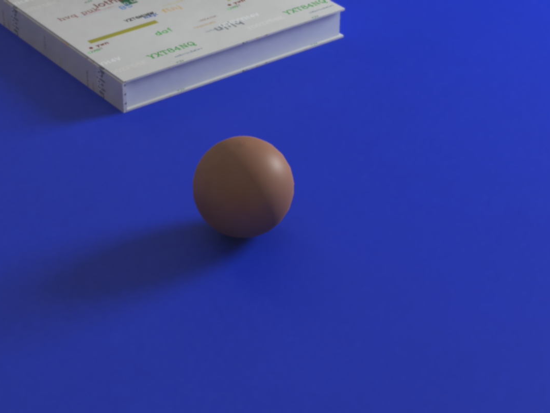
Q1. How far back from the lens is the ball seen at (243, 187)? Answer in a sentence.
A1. I'd say 57.4 cm.

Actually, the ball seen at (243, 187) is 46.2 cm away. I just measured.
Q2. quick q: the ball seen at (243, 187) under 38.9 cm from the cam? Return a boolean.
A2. false

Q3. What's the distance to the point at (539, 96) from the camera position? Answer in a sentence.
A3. It's 57.2 cm away.

